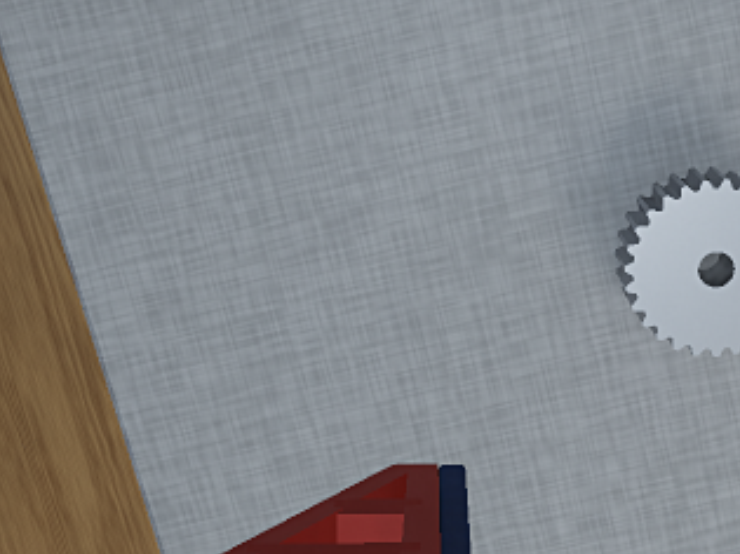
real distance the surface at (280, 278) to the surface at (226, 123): 48 mm.
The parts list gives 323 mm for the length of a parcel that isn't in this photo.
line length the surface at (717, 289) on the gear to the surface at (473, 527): 105 mm.
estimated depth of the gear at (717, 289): 363 mm.
